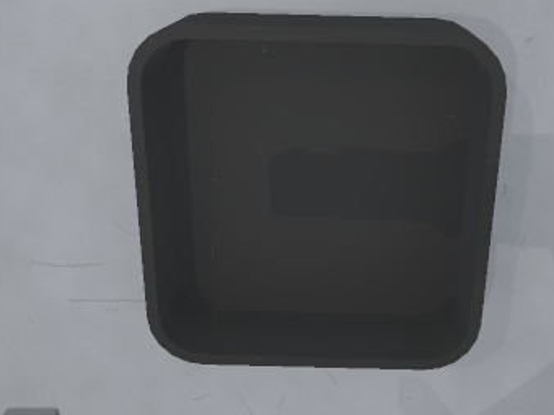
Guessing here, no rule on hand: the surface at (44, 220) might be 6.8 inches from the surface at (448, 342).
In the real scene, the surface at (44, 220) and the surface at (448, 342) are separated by 6.1 inches, point to point.
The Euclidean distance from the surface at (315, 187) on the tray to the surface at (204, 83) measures 2.1 inches.
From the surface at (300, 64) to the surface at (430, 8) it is 1.9 inches.
